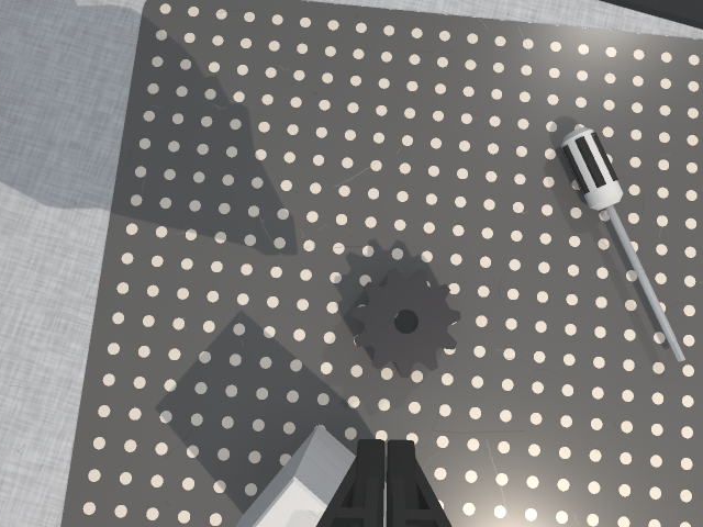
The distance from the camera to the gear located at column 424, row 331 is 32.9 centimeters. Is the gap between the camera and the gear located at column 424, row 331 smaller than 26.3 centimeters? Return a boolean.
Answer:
False
